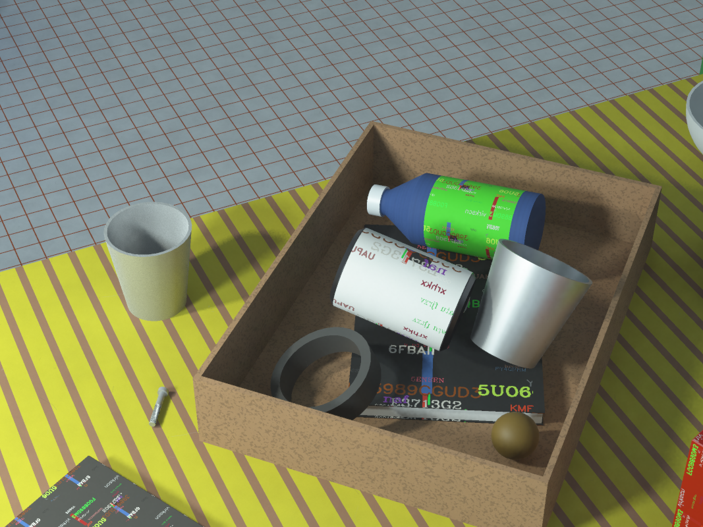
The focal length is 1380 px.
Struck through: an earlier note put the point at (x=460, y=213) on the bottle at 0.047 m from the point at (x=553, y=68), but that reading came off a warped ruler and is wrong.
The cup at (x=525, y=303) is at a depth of 1.157 m.
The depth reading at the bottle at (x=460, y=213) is 1.283 m.
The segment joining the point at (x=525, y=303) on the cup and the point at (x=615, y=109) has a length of 0.476 m.
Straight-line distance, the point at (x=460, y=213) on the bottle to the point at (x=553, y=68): 1.819 m.
